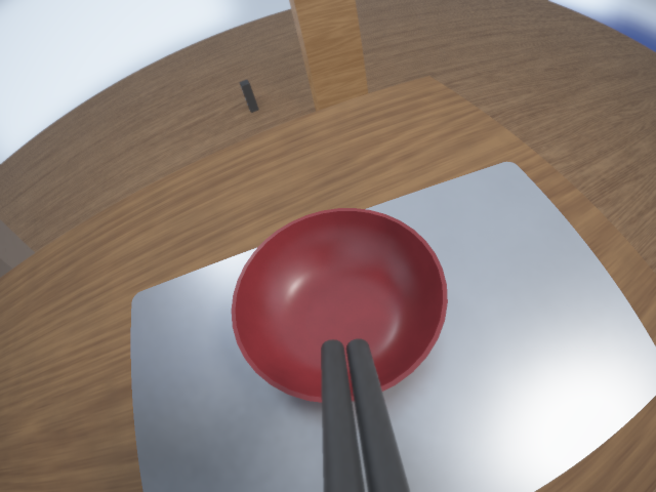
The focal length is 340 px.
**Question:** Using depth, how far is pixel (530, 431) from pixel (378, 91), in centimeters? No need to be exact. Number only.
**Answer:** 43

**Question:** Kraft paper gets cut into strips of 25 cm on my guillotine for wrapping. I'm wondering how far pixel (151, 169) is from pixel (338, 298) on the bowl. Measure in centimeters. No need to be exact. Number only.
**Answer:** 200

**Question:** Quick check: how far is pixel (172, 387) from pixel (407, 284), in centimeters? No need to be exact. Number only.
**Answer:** 20

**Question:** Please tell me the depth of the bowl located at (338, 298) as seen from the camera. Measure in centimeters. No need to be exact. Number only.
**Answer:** 25

